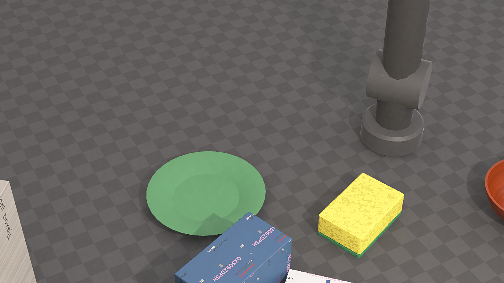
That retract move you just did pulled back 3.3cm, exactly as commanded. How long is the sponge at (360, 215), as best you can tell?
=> 10.2cm.
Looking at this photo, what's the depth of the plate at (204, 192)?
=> 107.6cm.
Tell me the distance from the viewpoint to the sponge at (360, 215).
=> 100.2cm.
